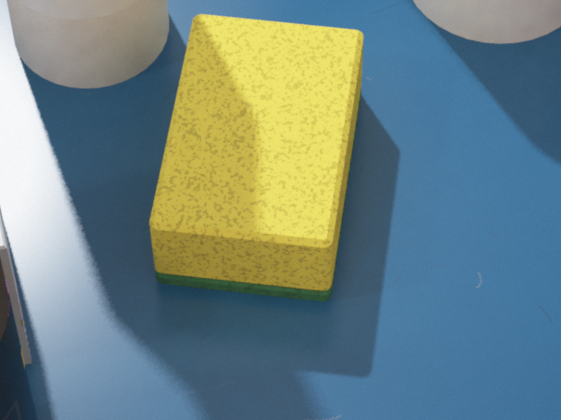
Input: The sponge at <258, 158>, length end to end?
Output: 10.1 centimetres.
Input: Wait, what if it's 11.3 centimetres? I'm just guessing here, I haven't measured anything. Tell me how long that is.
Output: 10.1 centimetres.
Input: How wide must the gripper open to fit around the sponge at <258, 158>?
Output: 6.6 centimetres.
